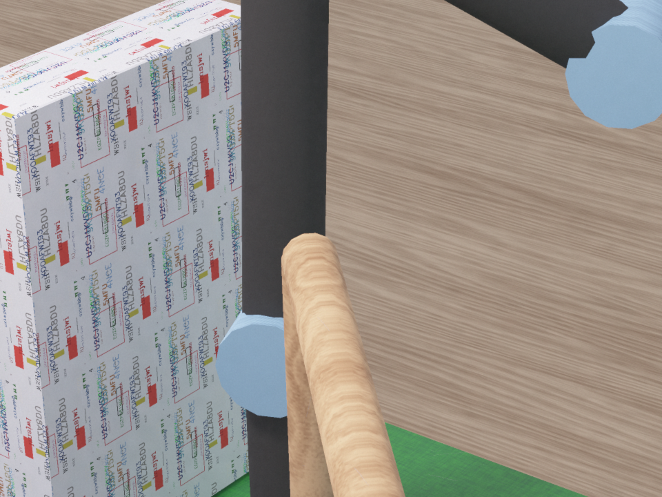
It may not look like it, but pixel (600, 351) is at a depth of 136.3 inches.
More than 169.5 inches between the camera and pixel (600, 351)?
No
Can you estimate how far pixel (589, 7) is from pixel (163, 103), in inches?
12.9
